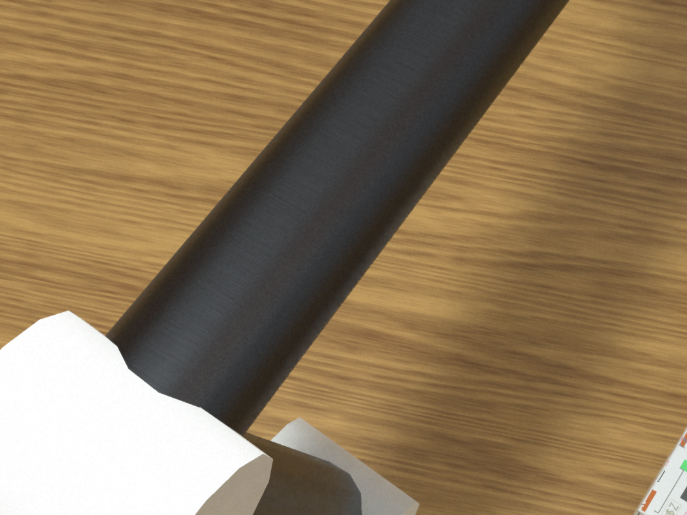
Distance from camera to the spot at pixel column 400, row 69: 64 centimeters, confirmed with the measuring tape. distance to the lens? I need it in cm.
64 centimeters.
